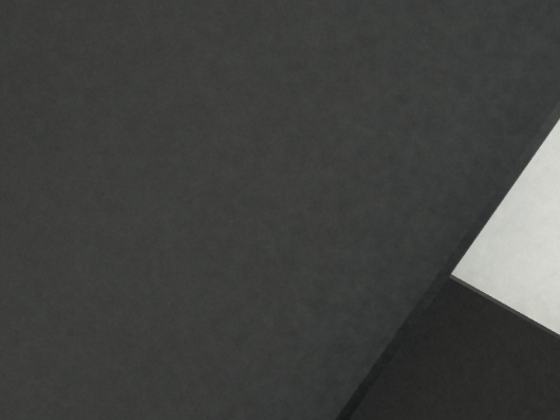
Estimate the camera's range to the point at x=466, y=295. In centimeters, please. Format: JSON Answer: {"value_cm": 71.5}
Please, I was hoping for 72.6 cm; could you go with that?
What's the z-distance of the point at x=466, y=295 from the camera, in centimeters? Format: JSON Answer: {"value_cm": 71.5}
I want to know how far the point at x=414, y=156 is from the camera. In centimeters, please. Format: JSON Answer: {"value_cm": 50.2}
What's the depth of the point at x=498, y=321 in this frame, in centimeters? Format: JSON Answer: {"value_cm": 71.1}
